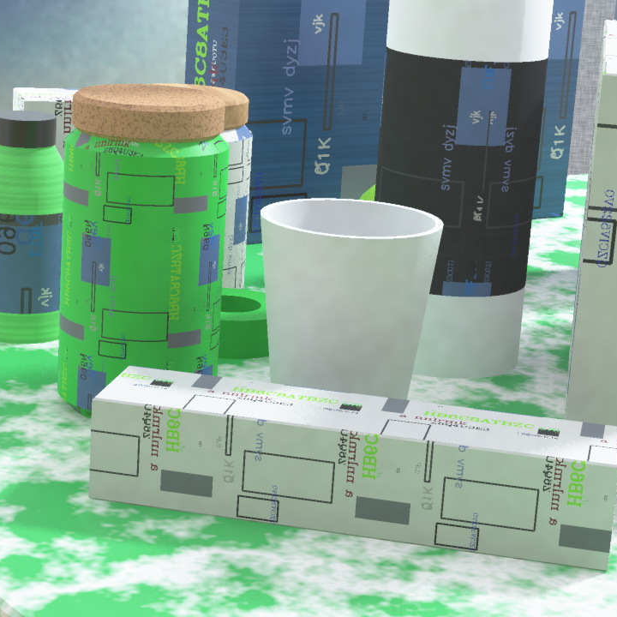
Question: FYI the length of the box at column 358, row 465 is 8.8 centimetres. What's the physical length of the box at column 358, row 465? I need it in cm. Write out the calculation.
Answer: True span ≈ 8.8 cm (your figure)
Answer: 8.8 cm
